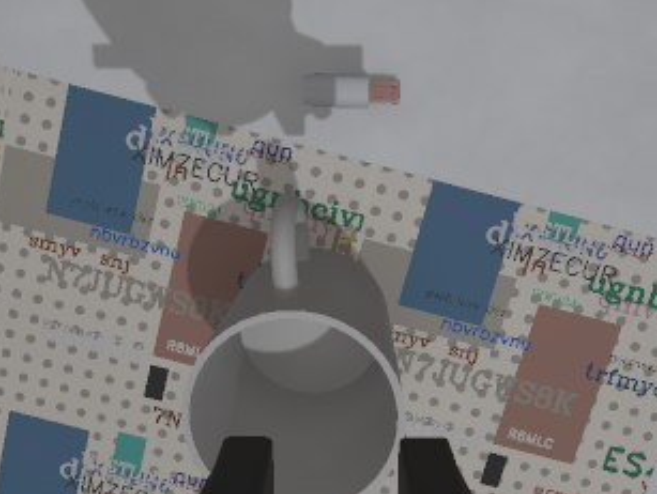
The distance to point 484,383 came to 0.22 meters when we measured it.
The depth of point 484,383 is 0.22 meters.
